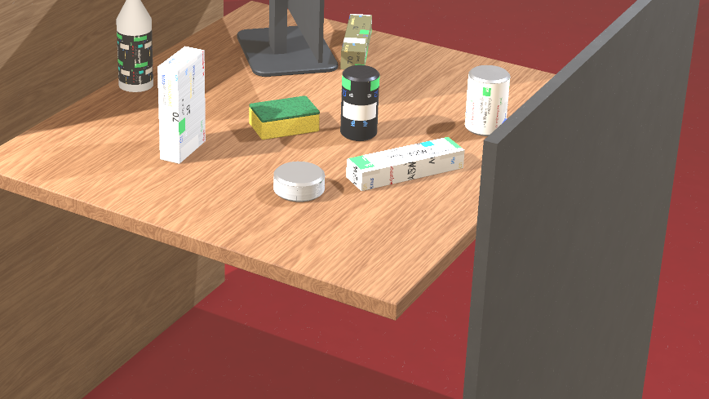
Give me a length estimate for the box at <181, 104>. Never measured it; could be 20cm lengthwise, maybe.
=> Around 19cm, longest side.
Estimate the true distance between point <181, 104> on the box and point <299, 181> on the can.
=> The distance is about 25cm.
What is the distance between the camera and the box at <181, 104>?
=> 258cm or so.
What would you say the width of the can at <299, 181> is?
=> Probably around 8cm.
